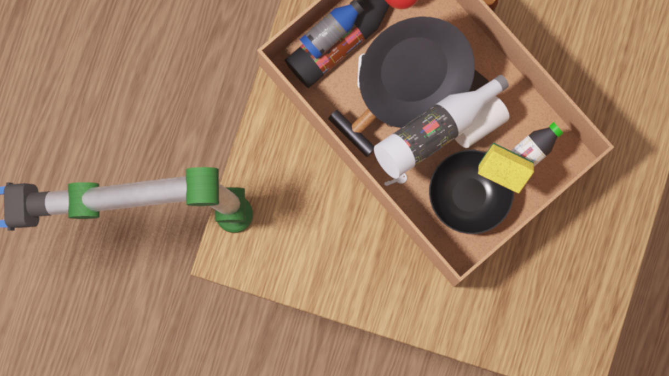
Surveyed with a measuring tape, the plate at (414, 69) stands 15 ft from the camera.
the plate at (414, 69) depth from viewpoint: 15 ft
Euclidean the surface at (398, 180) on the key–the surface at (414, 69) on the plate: 1 ft
